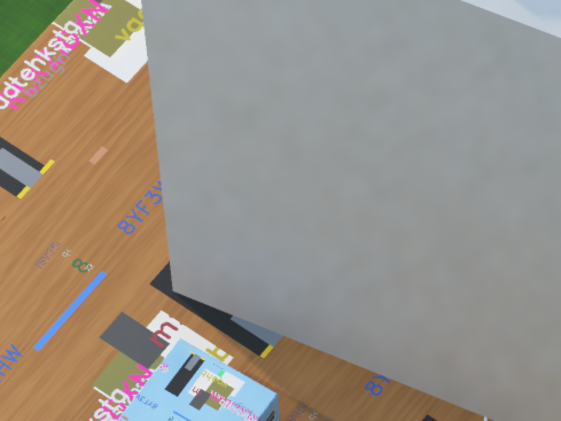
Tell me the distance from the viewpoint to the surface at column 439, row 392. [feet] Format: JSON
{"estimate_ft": 8.4}
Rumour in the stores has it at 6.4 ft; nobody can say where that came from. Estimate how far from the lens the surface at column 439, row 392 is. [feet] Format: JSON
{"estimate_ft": 8.4}
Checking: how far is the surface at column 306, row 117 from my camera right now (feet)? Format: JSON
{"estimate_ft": 7.6}
